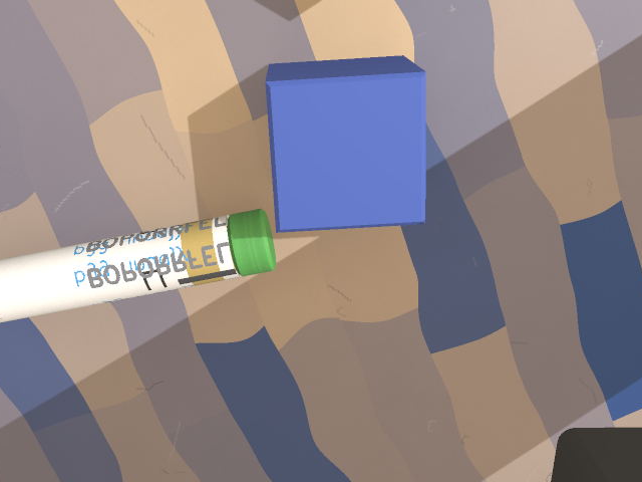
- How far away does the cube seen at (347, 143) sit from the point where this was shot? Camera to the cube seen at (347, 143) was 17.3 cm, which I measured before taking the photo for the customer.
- 17.3 cm.
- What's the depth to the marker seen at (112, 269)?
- 20.2 cm.
